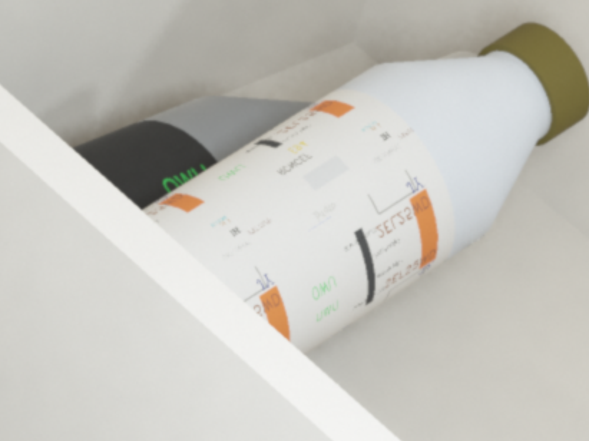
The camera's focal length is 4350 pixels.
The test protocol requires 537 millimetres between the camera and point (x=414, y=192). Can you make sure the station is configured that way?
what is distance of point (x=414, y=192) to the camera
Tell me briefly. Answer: Point (x=414, y=192) has a depth from the camera of 1089 millimetres.
